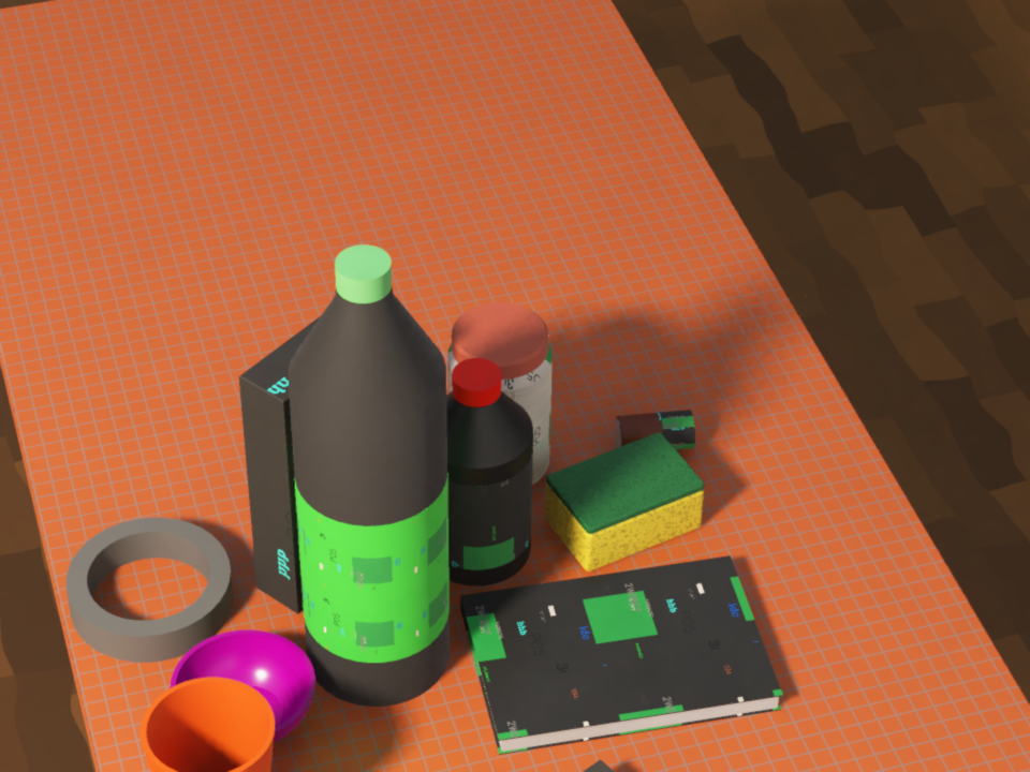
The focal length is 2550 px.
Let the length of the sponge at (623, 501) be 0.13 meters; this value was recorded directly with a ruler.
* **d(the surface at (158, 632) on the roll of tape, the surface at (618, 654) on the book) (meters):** 0.38
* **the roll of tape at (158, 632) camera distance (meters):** 2.08
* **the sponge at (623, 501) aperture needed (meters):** 0.09
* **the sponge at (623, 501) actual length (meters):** 0.13
